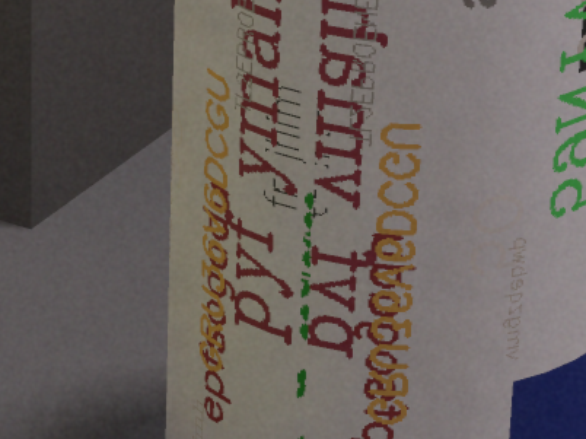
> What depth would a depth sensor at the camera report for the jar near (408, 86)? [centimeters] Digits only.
48.8
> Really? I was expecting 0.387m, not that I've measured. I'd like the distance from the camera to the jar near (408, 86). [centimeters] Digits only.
48.8
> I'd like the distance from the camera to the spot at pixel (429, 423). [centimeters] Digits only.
51.2
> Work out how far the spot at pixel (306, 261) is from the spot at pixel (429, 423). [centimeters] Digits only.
3
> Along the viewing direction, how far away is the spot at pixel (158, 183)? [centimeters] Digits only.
65.3
